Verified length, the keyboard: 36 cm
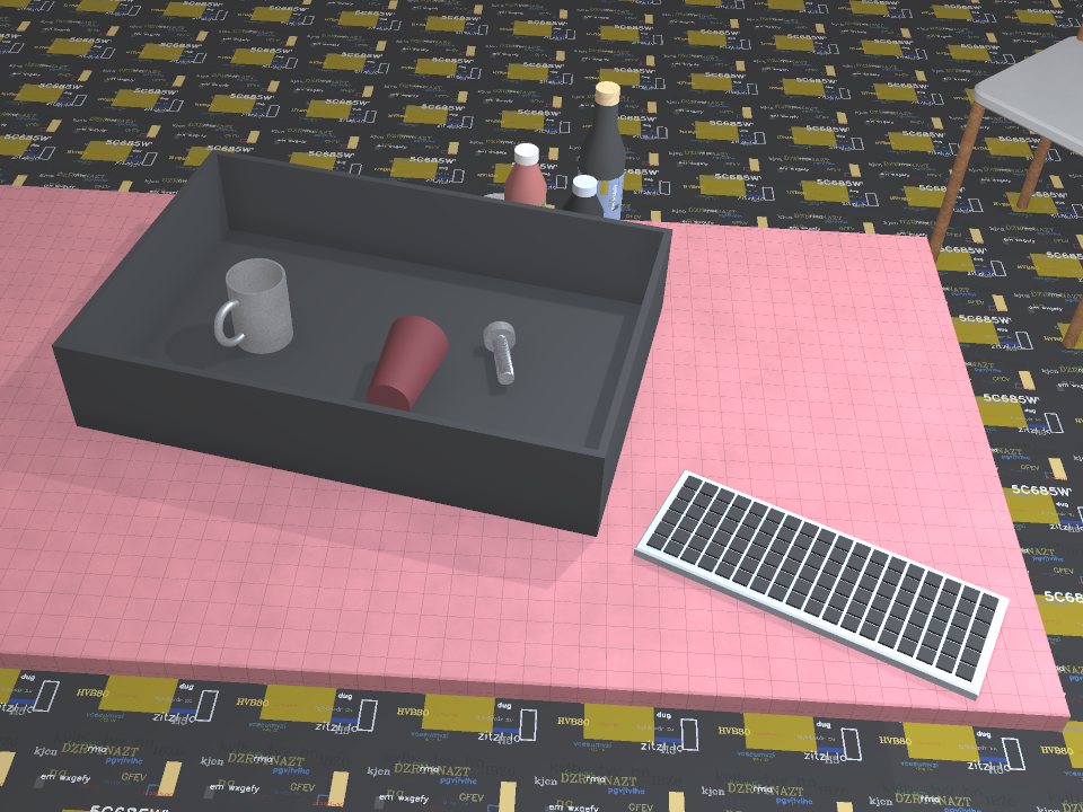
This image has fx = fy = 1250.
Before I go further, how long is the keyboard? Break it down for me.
True size ≈ 36.0 cm (given)
There's nothing to calculate: the length is 36.0 cm.
